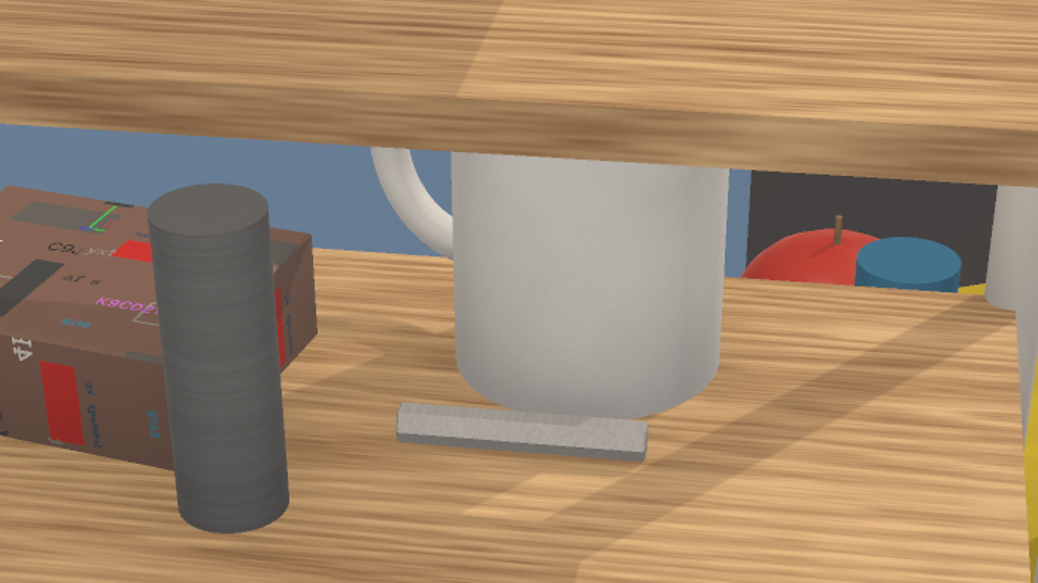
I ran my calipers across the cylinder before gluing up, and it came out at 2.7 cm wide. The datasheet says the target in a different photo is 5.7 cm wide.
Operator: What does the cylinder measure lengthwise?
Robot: 8.5 cm
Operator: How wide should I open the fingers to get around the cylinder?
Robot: 2.7 cm
